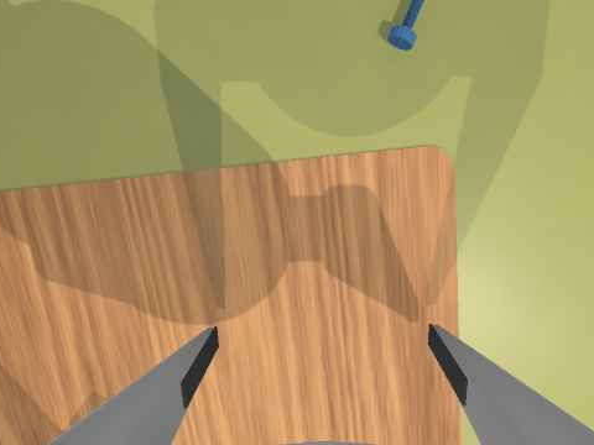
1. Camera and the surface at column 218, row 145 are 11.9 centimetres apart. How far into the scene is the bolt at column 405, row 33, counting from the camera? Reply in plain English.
The z-distance from the camera to the bolt at column 405, row 33 is 9.9 centimetres.
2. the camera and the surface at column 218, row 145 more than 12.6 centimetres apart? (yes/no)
No.
